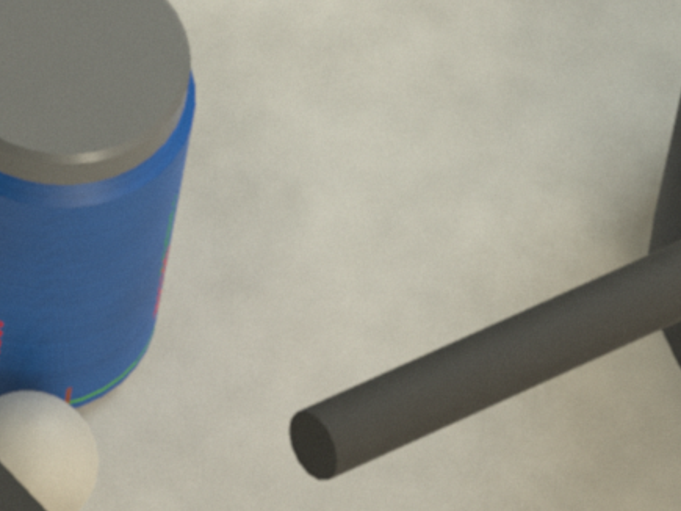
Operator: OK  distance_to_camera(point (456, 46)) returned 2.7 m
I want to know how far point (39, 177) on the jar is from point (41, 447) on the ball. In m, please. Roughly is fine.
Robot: 0.1
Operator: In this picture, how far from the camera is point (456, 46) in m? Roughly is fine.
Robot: 2.7
